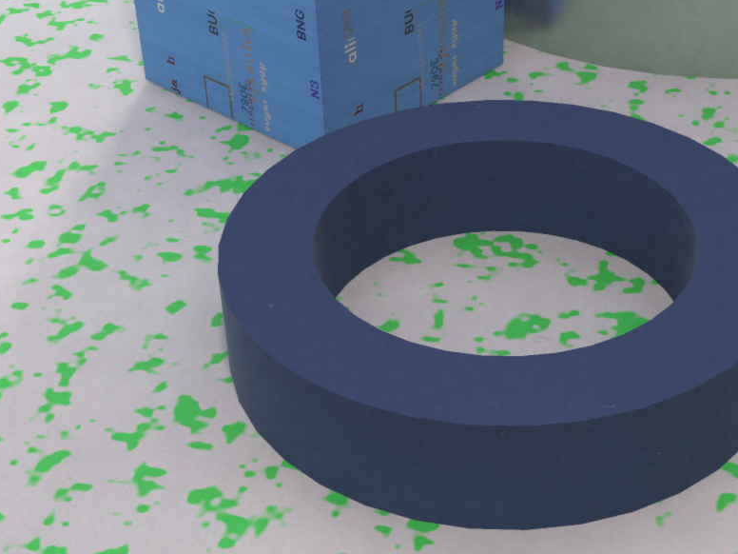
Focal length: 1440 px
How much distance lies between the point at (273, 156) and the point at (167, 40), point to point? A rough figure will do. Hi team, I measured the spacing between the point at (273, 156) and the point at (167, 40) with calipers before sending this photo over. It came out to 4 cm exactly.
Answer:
It comes to 4 cm.
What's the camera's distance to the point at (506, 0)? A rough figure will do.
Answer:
It's 34 cm away.
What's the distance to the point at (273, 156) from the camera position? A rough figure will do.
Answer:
31 cm.
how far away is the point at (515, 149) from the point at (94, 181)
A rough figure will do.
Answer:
9 cm
